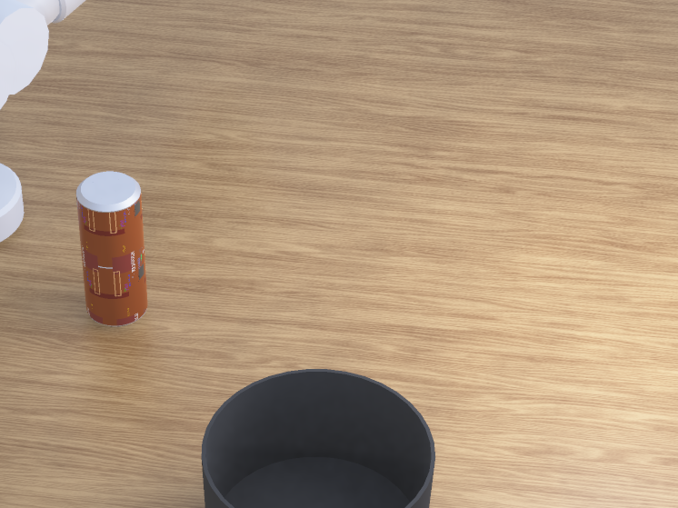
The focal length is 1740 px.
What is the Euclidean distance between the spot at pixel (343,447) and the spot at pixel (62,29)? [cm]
69
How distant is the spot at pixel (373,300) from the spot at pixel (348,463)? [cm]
20
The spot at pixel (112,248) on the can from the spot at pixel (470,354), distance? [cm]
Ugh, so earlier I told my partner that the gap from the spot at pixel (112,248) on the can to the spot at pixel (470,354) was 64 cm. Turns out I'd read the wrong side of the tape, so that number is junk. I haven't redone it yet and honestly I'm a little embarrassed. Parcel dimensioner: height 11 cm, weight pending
32
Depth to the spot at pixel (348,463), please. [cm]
138
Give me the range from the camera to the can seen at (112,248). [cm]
144
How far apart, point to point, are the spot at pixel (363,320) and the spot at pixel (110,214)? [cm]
25
